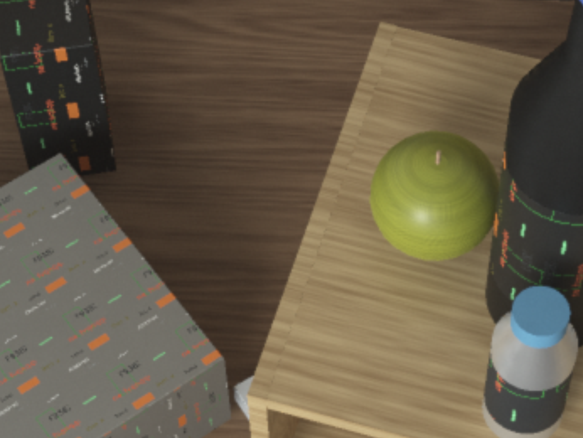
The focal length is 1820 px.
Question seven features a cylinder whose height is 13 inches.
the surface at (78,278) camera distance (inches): 52
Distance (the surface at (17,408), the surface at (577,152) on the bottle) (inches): 20
